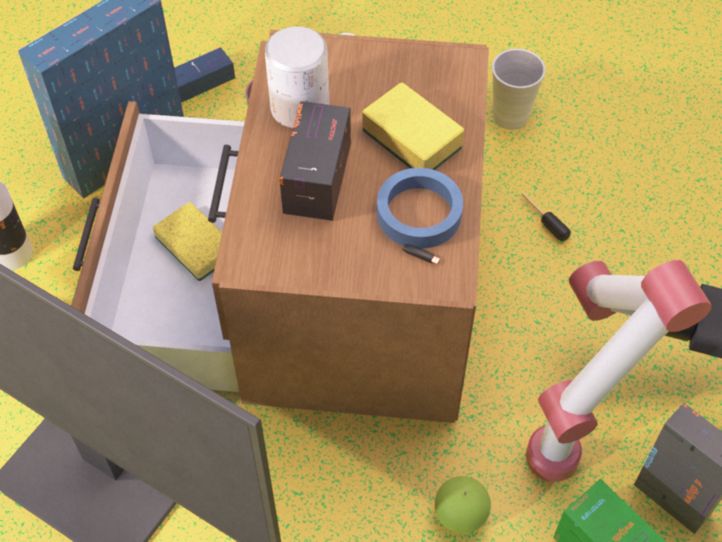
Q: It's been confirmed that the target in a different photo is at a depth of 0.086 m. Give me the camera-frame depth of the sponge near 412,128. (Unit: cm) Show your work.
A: True size: about 7.8 cm
Edge pixels: (393, 154), (431, 104)
Size in pixels = sqrt((431 - 393)^2 + (154 - 104)^2) = 63 px
Focal length: about 1130 px
Distance from the camera = focal length * true size / size in pixels = 1130 * 7.8 / 63 = 139.9 cm
